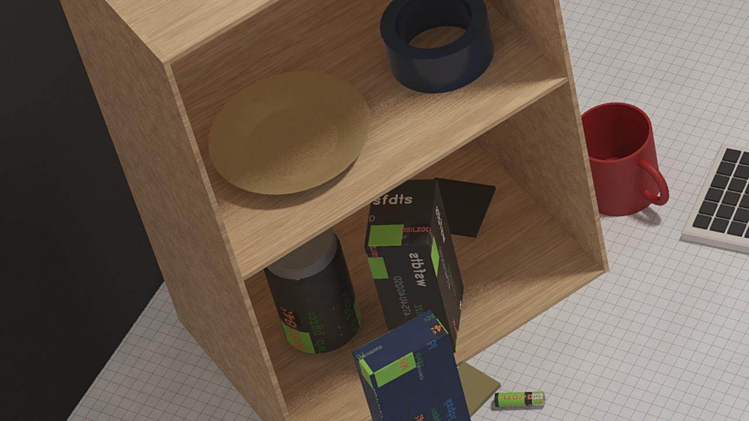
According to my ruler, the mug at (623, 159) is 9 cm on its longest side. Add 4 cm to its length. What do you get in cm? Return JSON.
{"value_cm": 13}
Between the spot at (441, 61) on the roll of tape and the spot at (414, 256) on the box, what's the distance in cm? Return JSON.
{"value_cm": 16}
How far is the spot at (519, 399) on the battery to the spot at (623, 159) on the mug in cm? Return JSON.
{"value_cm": 21}
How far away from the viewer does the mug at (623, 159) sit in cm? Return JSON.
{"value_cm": 222}
